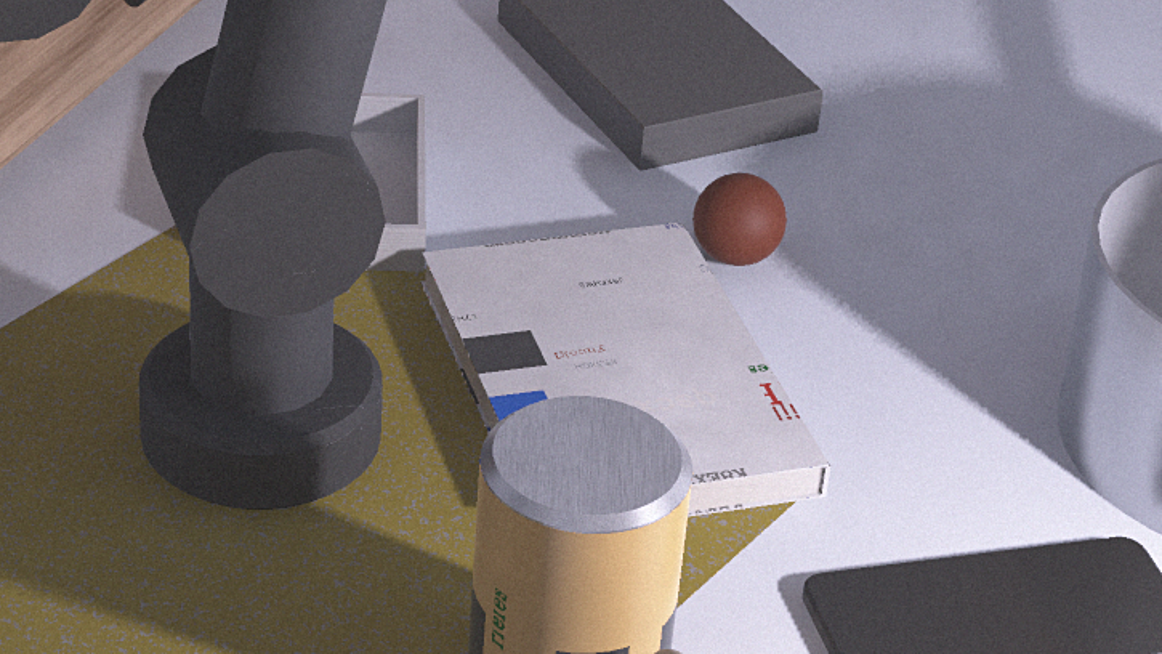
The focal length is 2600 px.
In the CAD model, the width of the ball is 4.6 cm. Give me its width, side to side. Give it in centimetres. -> 4.6 cm
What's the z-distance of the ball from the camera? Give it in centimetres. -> Approx. 130.5 cm
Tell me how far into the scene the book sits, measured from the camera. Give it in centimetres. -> Approx. 123.9 cm
